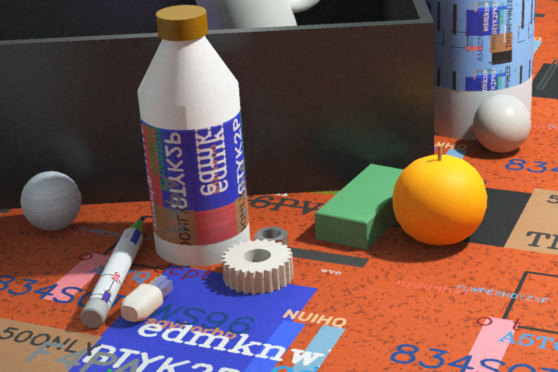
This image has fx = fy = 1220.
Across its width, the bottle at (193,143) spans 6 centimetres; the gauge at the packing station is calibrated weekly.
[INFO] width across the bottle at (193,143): 6 centimetres
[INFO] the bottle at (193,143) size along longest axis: 16 centimetres
